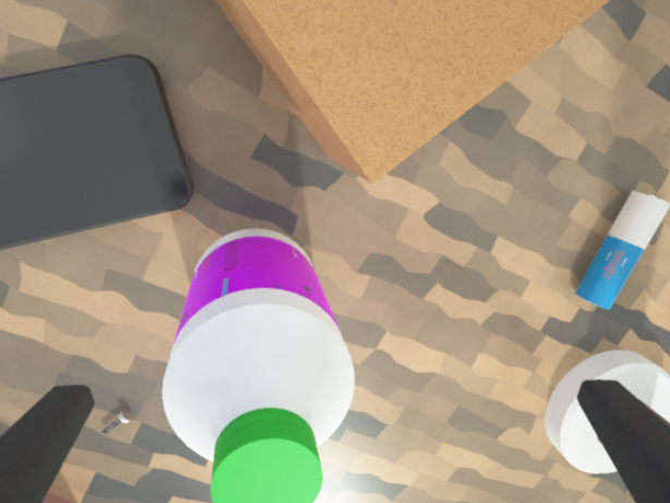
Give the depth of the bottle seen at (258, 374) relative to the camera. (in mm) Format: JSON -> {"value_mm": 138}
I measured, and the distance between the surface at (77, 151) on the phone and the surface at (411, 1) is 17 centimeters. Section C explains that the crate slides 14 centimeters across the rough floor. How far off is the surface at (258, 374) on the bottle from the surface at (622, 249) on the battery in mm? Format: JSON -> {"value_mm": 251}
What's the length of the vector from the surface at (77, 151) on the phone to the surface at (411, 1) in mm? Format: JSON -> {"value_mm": 170}
